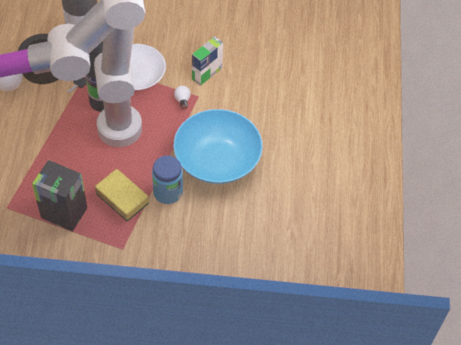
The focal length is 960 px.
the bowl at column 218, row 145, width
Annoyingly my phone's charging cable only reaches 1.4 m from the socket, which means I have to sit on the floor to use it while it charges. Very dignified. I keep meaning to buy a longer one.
Around 0.18 m
